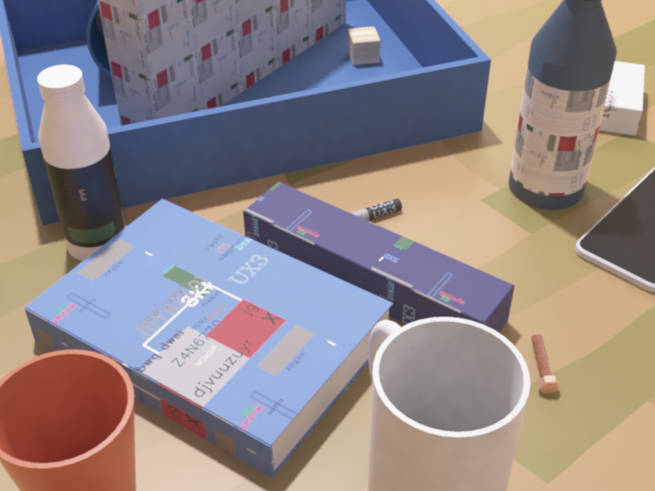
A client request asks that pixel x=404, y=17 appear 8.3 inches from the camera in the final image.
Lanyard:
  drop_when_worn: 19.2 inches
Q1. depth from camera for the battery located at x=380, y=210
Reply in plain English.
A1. Looks like 29.7 inches.

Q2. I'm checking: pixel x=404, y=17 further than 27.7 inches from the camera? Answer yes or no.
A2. Yes.

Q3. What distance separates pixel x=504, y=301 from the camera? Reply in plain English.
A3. About 25.3 inches from the camera.

